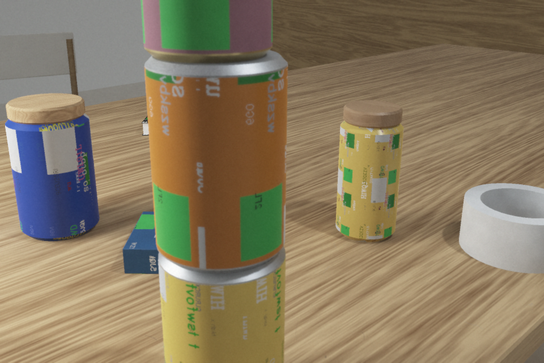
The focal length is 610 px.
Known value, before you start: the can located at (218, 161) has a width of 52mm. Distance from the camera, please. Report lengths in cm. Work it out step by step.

Physical span ≈ 5.2 cm, as given
Edges: (150, 166), (285, 159)
Span in pixels = √((285 − 150)² + (166 − 159)²) = 135 px
Depth = focal length × physical span ÷ span in pixels = 610 × 5.2 ÷ 135 = 23.5 cm
